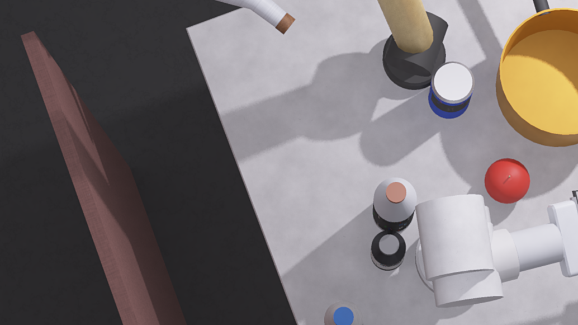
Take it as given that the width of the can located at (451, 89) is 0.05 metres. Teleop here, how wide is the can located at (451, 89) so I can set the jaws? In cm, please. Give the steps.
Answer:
True size: about 5.0 cm (from the question)
There's nothing to calculate: the width is 5.0 cm.
